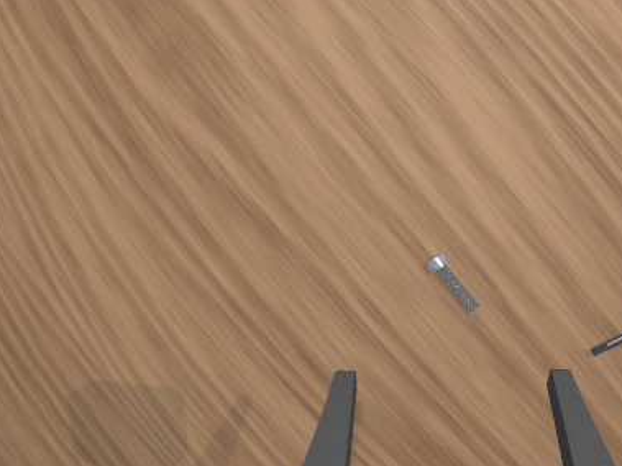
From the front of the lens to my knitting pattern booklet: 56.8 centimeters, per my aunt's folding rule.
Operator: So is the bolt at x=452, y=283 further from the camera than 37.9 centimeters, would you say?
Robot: No
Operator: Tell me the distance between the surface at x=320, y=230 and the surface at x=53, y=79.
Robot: 24.7 centimeters
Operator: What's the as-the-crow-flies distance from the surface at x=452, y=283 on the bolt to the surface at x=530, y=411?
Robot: 9.9 centimeters
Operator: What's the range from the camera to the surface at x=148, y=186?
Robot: 36.2 centimeters
